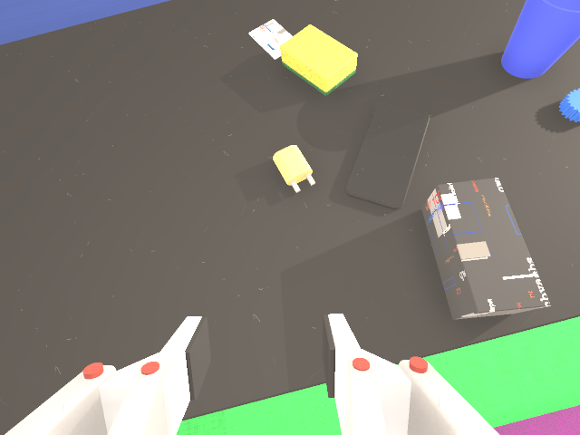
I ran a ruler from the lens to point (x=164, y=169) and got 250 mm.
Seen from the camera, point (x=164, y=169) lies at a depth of 250 mm.
